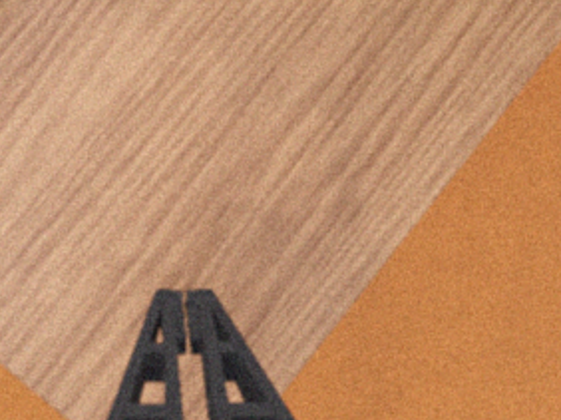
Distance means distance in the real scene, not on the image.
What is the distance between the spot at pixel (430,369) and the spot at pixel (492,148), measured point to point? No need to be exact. That's roughly 47 cm.
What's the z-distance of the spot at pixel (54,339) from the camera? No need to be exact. Approximately 21 cm.
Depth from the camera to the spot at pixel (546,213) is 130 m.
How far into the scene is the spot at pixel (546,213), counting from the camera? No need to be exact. Roughly 127 cm. The 130 m figure must have the wrong number or unit.
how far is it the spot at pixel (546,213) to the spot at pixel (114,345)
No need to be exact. Estimated: 120 cm.
